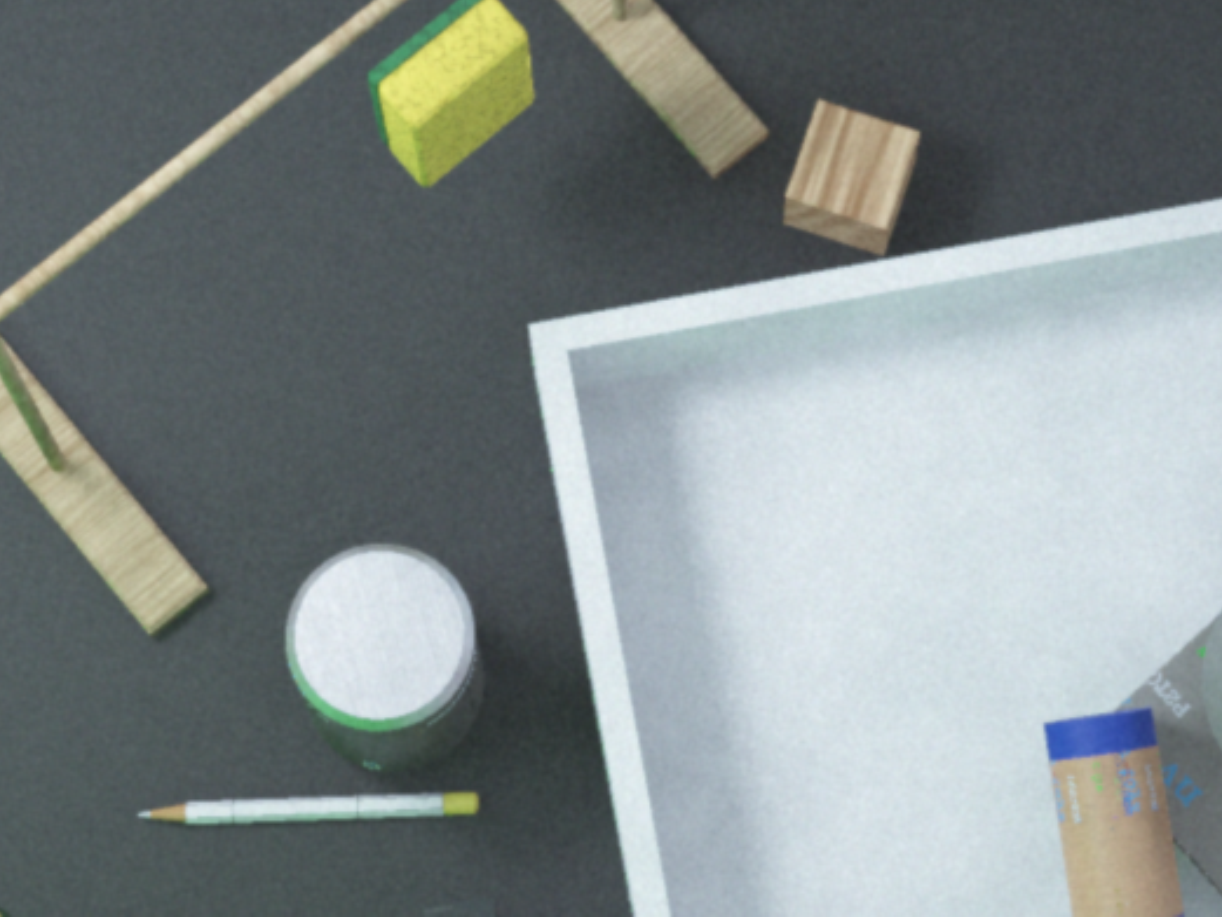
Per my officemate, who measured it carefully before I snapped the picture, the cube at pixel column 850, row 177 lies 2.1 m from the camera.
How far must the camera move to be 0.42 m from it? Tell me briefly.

Going by the figure you gave, it's 1.68 m.

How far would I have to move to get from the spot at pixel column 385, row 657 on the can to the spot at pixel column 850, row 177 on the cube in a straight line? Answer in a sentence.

The vector from the spot at pixel column 385, row 657 on the can to the spot at pixel column 850, row 177 on the cube has a length of 0.29 m.

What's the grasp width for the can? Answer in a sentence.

The span of the can from edge to edge is 0.07 m.

